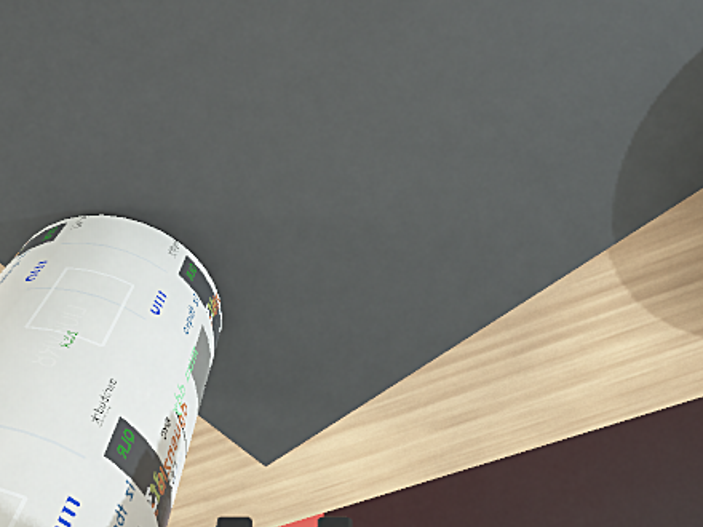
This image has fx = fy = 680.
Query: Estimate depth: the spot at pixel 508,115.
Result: 7.3 inches
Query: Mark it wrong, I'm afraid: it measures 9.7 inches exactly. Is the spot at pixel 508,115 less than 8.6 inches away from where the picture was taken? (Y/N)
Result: N
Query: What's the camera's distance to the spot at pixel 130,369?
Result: 7.9 inches
